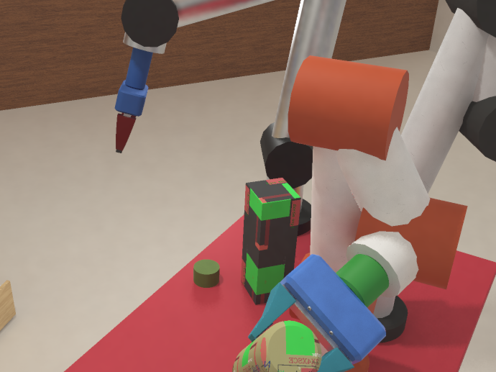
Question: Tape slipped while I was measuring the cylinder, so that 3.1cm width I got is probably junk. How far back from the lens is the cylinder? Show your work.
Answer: Actual size ≈ 4.7 cm
Edges: (193, 273), (218, 273)
Size in the image = 218 − 193 = 25 px
Focal length ≈ 630 px
Depth = focal length × actual size ÷ size in the image = 630 × 4.7 ÷ 25 = 118.4 cm
